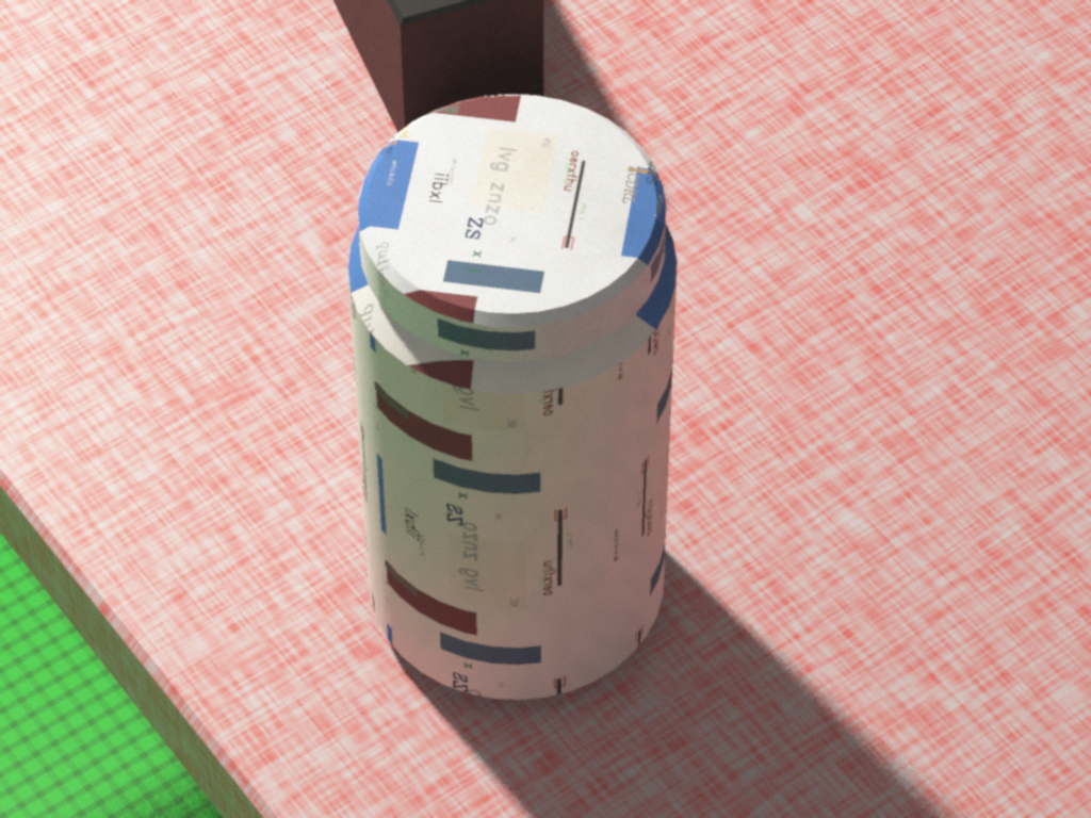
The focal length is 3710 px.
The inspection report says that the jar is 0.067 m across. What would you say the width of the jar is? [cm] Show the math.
True size = 6.7 cm (from the question)
Answer: 6.7 cm
